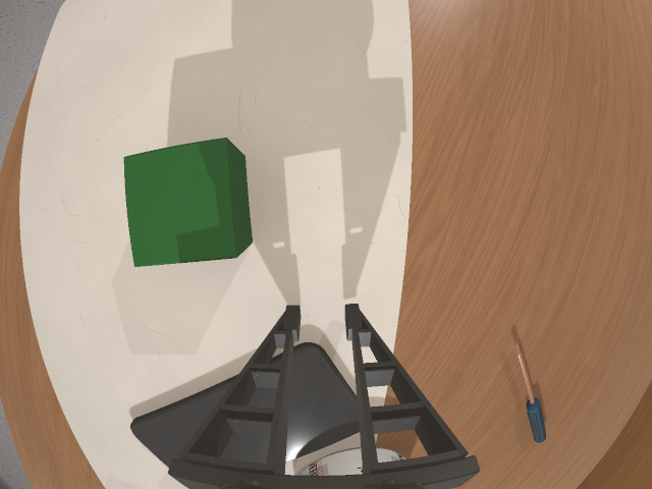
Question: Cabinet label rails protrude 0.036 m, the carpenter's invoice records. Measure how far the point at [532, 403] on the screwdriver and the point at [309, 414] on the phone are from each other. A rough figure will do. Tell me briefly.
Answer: About 0.18 m apart.

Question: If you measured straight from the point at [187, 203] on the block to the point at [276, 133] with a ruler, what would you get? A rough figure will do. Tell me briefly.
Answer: About 0.06 m.

